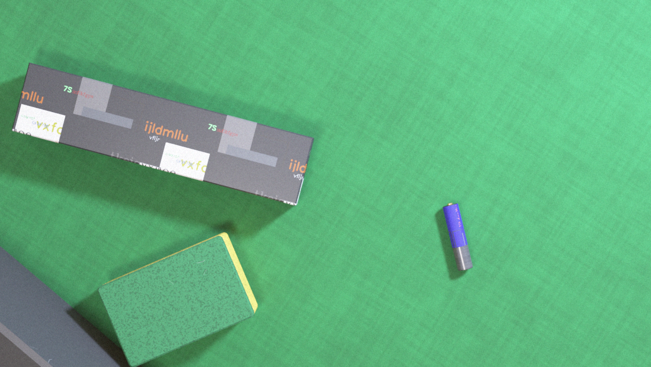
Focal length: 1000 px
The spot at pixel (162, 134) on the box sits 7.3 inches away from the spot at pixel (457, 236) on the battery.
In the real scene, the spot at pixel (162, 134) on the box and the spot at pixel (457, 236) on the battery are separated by 7.3 inches, point to point.
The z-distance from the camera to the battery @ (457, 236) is 23.8 inches.
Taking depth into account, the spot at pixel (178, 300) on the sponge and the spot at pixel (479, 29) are 9.6 inches apart.
